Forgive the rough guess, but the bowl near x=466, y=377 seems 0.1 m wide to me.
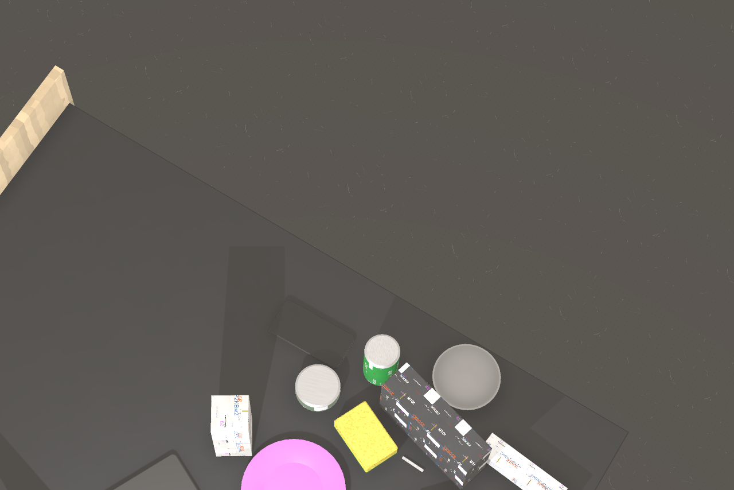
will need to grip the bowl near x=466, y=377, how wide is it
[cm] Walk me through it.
Depth ≈ 329.6 cm
Edge pixels: (443, 352), (490, 400)
Size in pixels = √((490 - 443)² + (400 - 352)²) = 67 px
Focal length ≈ 1740 px
Real size = depth · size in pixels / focal length = 329.6 · 67 / 1740 = 12.7 cm
